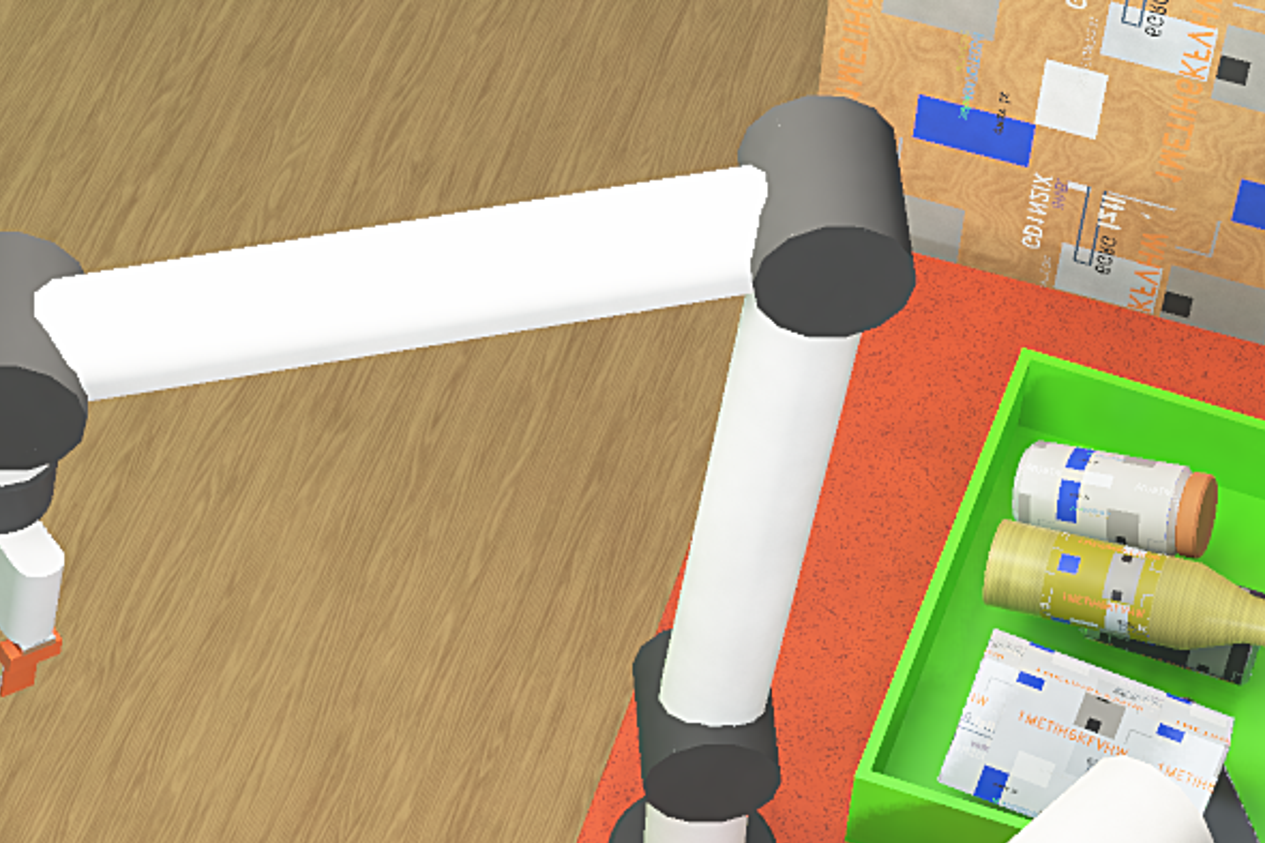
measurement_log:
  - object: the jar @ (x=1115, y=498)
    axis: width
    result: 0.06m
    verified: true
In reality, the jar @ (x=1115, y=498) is 0.06m wide.
